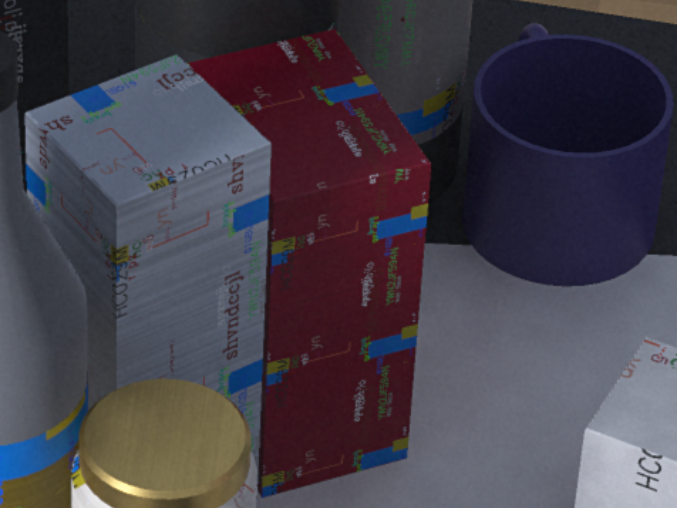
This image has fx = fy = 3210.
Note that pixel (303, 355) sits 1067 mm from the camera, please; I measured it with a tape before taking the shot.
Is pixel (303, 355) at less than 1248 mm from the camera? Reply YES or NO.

YES

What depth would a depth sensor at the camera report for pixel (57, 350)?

934 mm

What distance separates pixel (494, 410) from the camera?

1143 mm

